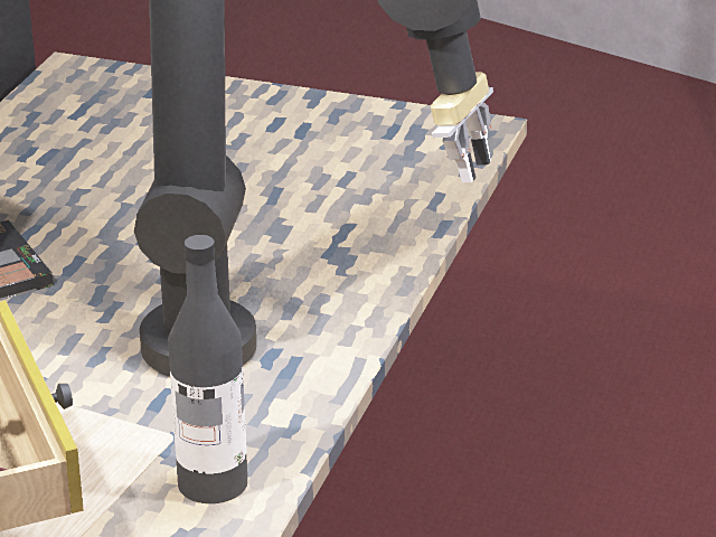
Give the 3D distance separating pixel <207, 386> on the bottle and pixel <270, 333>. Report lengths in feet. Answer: 1.2 ft
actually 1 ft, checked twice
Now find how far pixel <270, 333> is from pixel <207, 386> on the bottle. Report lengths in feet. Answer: 1 ft
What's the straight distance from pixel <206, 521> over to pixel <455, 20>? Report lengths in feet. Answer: 1.6 ft
